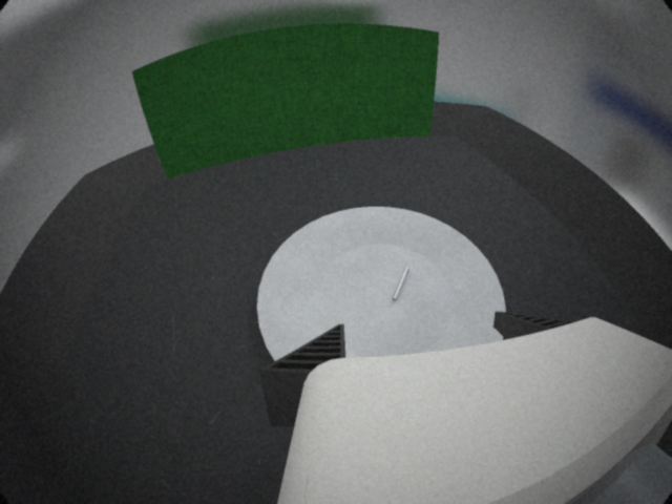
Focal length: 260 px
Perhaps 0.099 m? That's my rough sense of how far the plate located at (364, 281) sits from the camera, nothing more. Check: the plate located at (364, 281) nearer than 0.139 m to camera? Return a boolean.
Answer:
false
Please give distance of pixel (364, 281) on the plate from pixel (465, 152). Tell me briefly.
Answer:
0.41 m
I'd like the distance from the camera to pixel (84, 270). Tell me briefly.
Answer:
Approximately 1.452 m.
